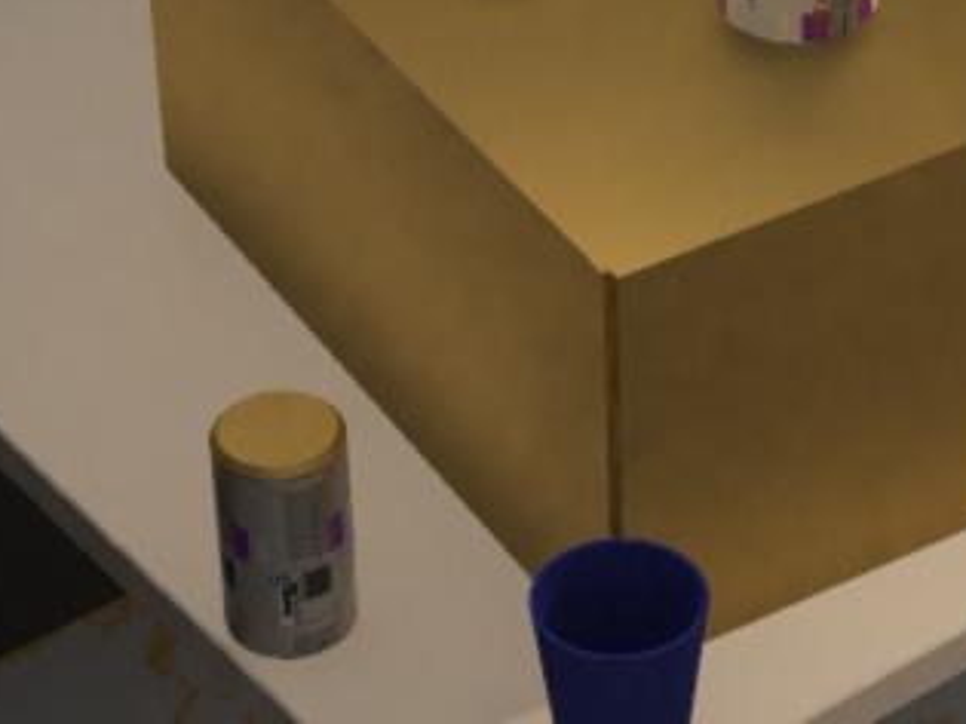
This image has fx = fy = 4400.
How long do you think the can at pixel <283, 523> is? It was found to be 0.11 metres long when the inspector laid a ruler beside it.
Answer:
0.11 metres
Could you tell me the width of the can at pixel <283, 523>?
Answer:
0.05 metres
